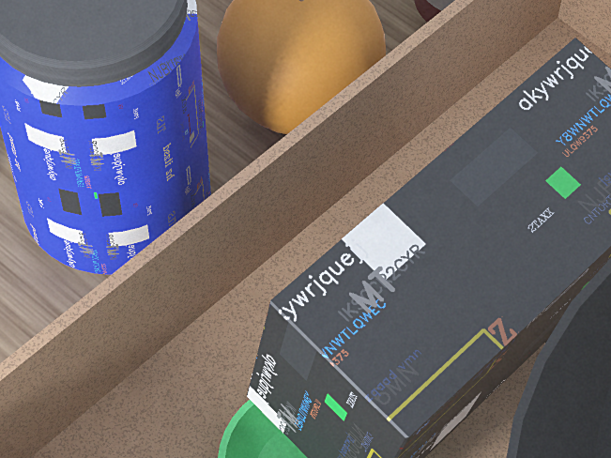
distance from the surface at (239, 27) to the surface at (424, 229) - 18 centimetres
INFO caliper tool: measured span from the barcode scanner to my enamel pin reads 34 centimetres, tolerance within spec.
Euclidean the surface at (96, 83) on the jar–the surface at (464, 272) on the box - 15.7 centimetres
